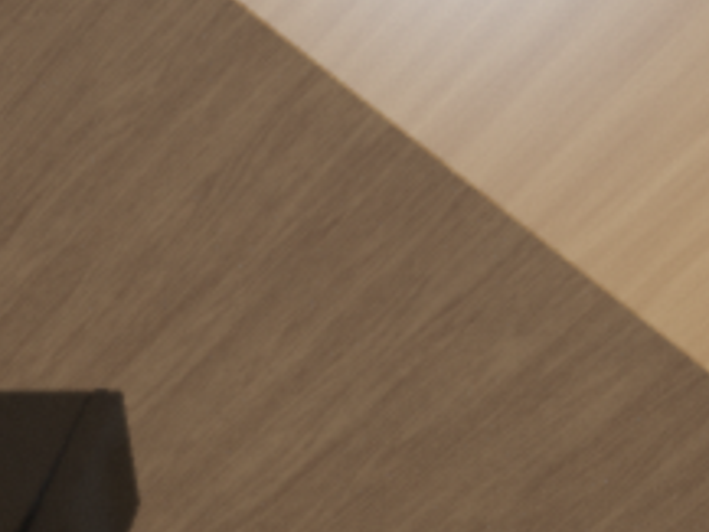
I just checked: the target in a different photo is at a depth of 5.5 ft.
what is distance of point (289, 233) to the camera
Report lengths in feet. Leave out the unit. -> 4.9
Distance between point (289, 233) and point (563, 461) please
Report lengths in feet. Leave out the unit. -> 1.3
